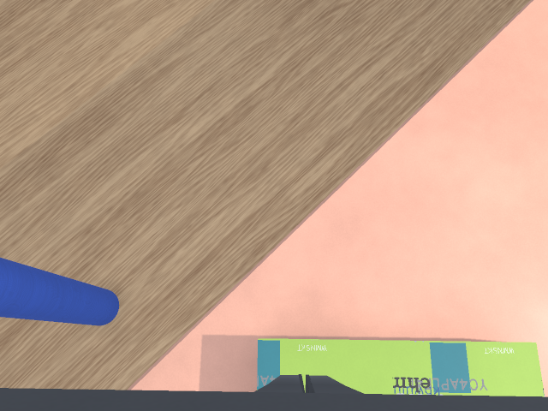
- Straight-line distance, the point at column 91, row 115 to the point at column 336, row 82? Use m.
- about 0.713 m
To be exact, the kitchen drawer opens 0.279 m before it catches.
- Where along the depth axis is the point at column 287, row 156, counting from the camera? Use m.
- about 1.212 m
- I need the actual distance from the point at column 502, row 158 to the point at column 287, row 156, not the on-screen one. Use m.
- about 0.922 m
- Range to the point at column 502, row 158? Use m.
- about 0.303 m
